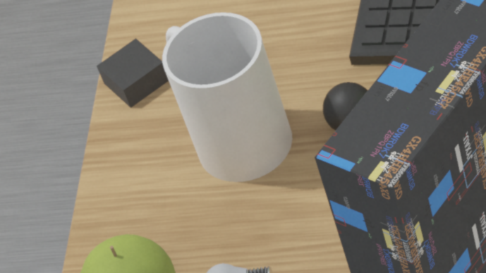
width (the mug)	0.073 m.
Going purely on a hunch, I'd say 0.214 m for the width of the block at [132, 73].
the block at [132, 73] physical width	0.045 m.
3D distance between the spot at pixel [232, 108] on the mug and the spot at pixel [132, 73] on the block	0.159 m.
